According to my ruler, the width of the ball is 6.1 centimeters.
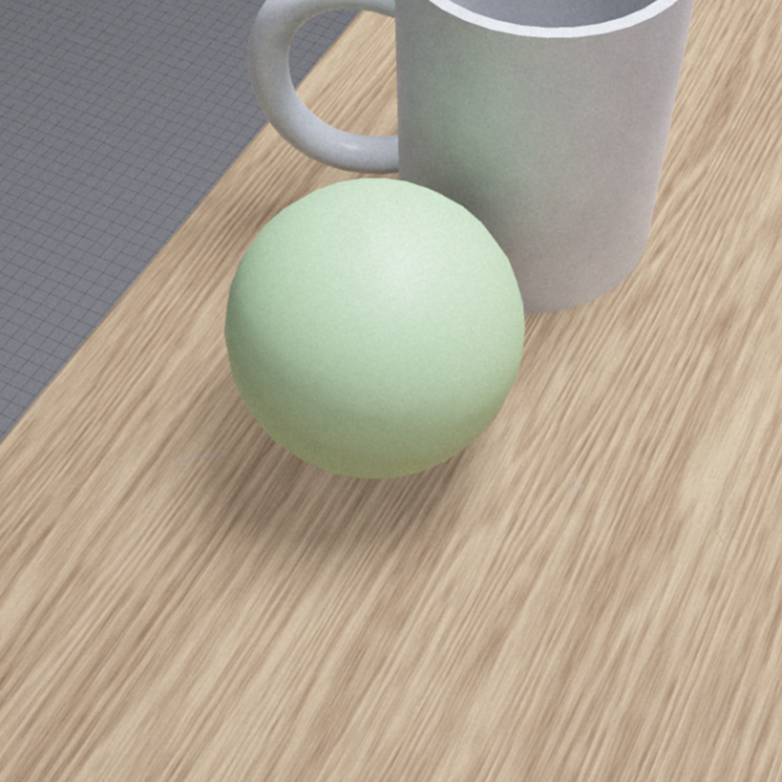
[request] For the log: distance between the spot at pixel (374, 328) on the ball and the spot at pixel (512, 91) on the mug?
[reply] ~6 centimeters
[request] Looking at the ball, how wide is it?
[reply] 6.1 centimeters
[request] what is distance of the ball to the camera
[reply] ~25 centimeters
